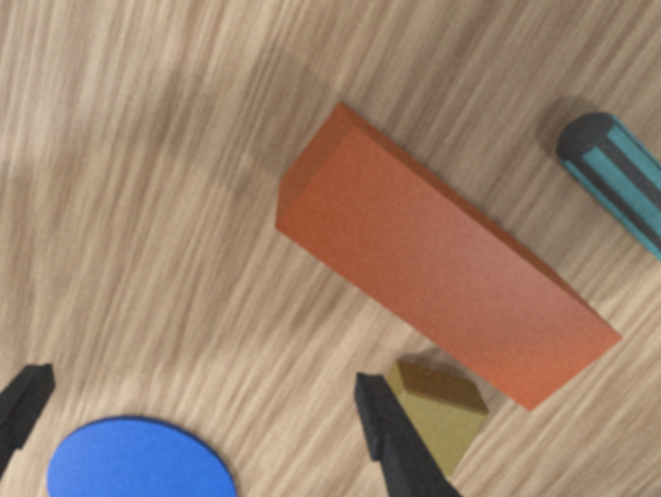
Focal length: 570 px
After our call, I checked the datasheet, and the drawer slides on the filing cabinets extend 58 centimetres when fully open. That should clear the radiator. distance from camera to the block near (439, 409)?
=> 22 centimetres
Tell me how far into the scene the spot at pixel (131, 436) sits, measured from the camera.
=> 24.2 centimetres
